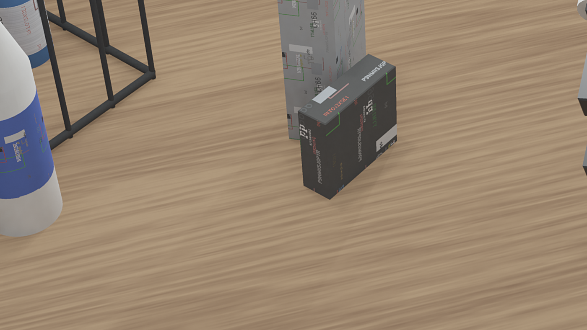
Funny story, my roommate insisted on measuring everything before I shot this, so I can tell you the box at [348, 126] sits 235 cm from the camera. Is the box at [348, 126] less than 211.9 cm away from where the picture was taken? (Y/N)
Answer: N
